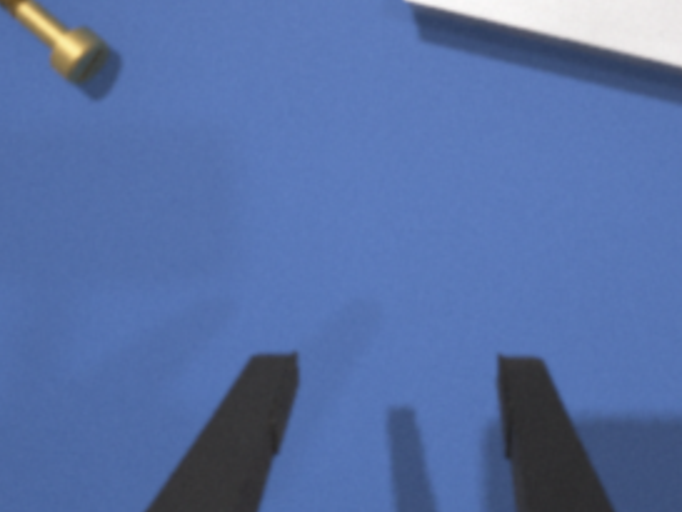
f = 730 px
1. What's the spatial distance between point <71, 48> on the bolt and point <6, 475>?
137 mm
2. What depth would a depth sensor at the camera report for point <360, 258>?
212 mm
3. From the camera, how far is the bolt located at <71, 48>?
202 mm
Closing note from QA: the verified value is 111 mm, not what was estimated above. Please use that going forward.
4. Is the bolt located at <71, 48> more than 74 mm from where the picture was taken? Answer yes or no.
yes
